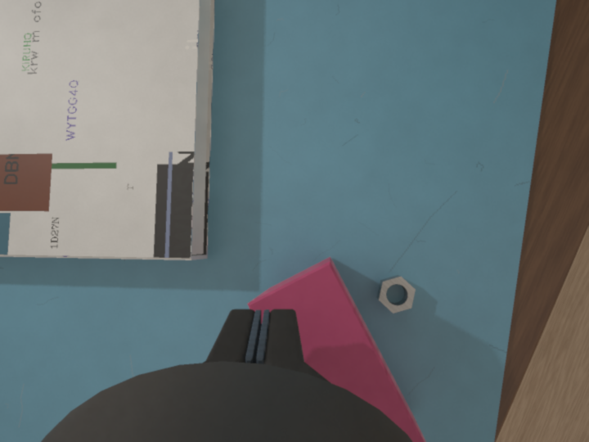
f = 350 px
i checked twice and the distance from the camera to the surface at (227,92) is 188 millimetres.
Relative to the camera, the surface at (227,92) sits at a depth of 188 millimetres.
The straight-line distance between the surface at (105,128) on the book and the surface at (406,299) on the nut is 166 millimetres.
